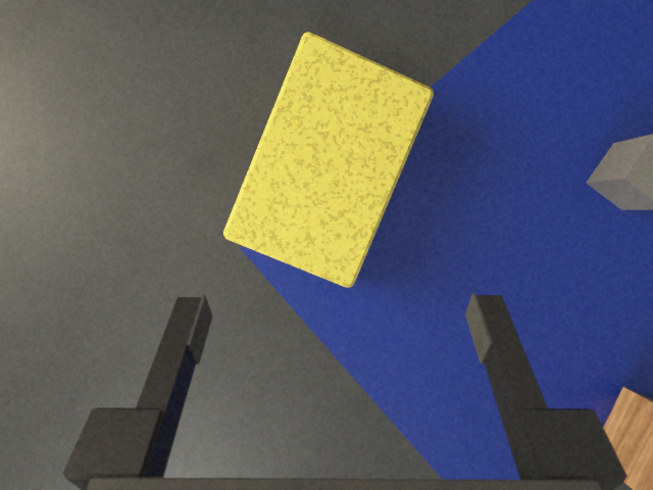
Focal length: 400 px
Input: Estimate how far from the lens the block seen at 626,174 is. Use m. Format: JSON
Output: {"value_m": 0.218}
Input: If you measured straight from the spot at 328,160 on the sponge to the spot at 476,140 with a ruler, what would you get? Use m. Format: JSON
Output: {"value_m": 0.101}
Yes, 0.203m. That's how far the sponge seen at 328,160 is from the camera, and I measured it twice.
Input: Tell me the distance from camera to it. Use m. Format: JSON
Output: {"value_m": 0.203}
